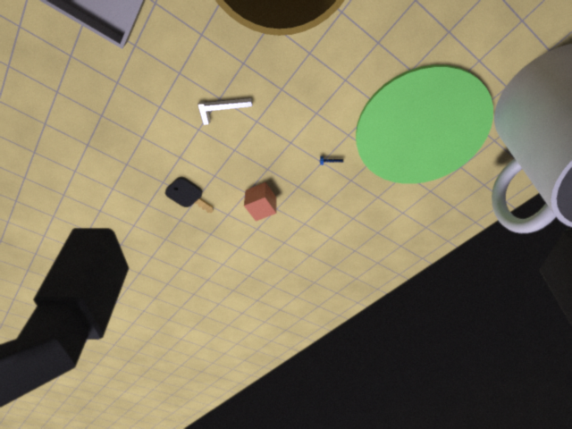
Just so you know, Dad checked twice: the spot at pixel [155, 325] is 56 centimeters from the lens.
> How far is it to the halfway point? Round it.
28 centimeters
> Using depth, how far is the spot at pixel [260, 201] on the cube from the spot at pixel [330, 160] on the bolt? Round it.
Approx. 7 centimeters
